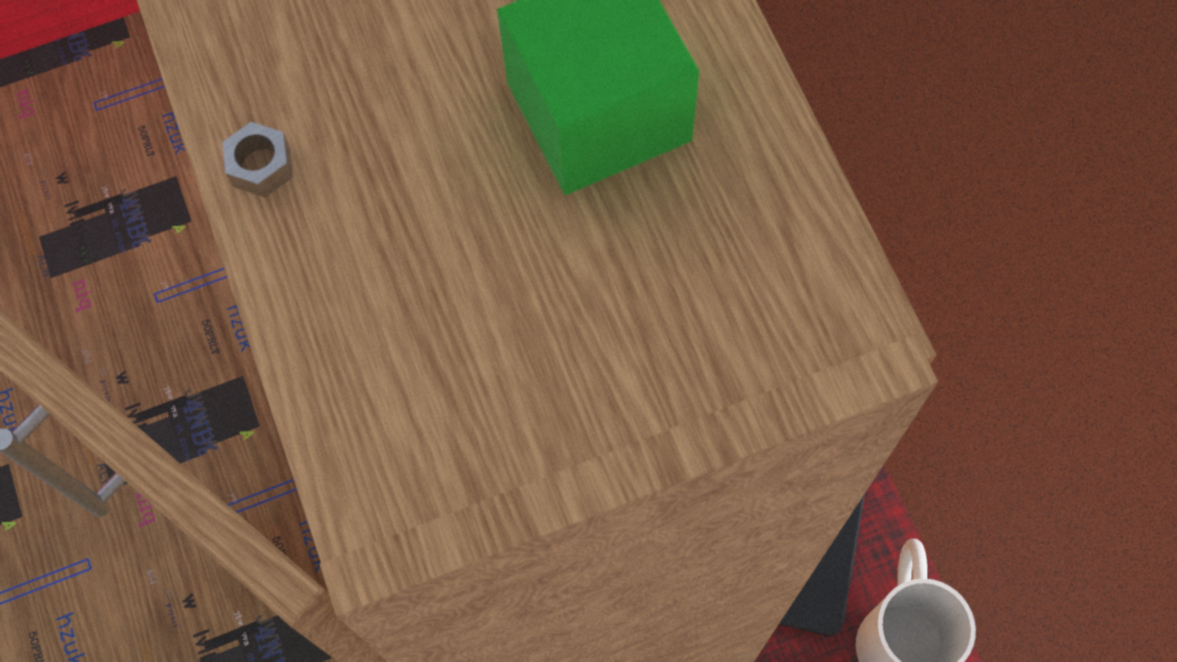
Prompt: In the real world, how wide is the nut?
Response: The nut: about 2.2 cm.

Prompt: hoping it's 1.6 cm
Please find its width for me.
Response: My estimate is 2.2 cm.

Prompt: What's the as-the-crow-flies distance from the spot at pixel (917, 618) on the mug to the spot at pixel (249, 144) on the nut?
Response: It's about 75.9 cm.

